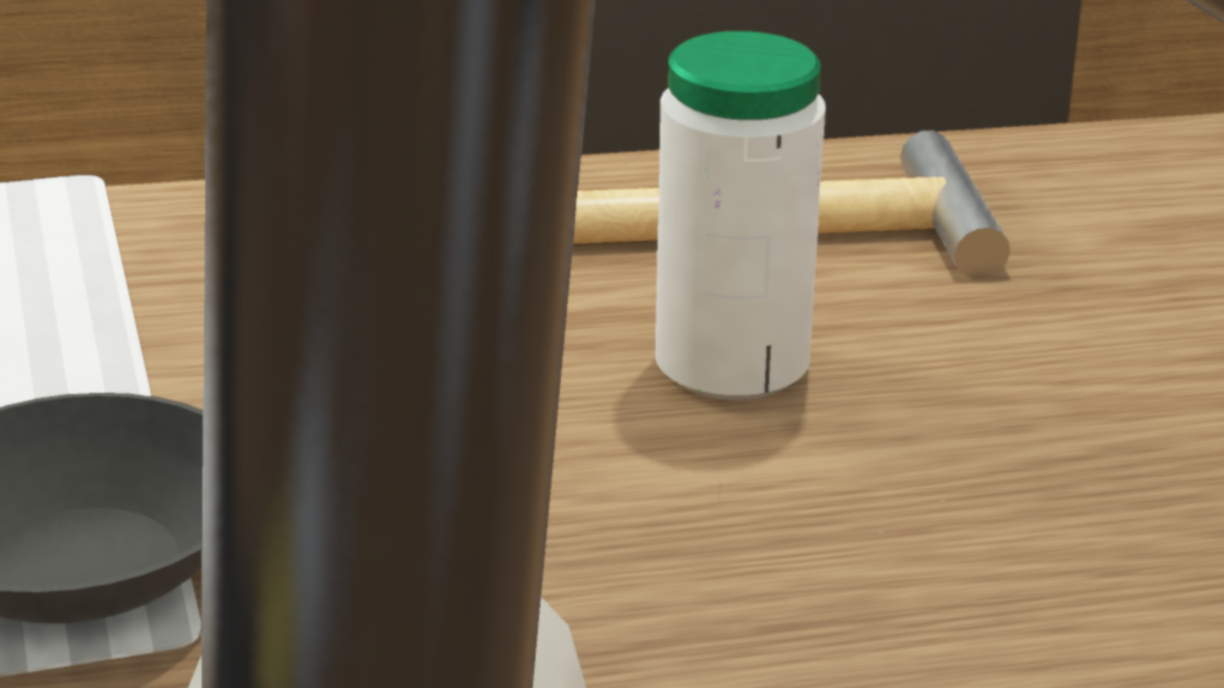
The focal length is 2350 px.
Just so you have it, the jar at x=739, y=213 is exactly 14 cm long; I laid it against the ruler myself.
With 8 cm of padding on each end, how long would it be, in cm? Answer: 30 cm.
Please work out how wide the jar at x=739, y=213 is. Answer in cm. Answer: 6 cm.
